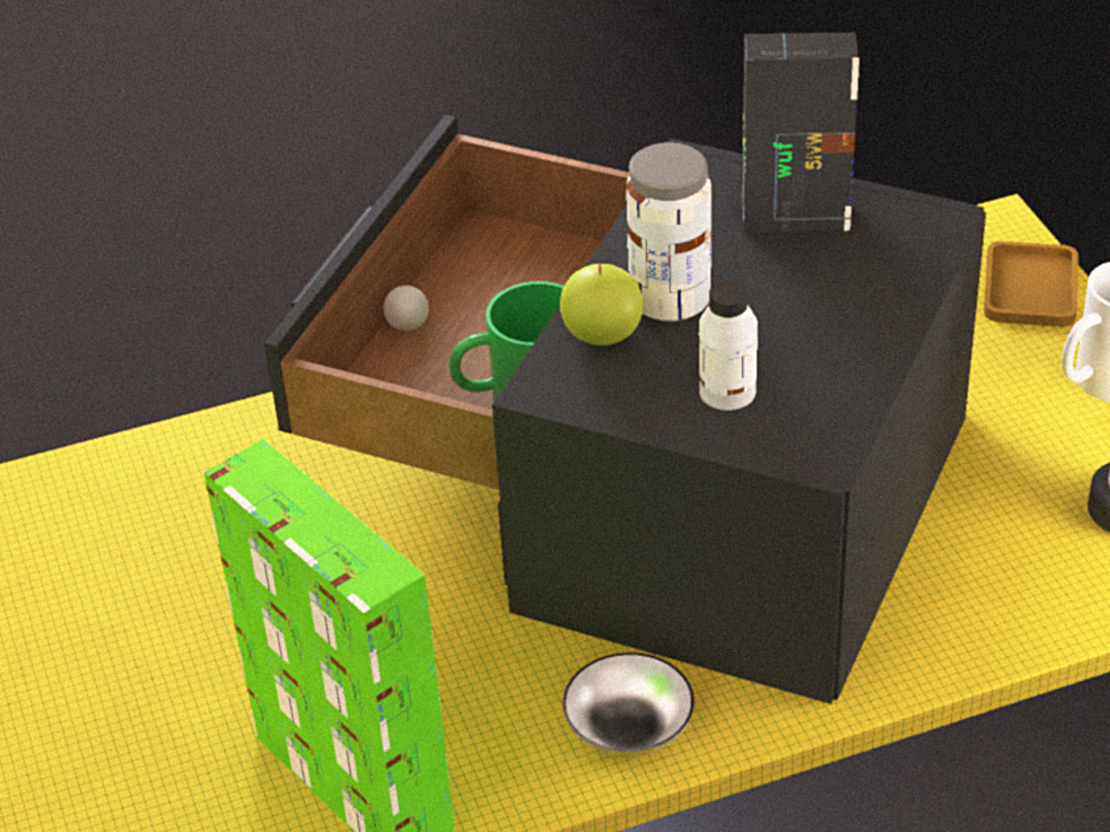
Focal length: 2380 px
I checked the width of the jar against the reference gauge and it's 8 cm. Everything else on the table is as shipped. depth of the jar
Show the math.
Real span = 8.0 cm (your figure)
Edge pixels: (627, 231), (709, 231)
Span in the image = 709 − 627 = 82 px
Distance from the camera = focal length × real span ÷ span in the image = 2380 × 8.0 ÷ 82 = 232.2 cm
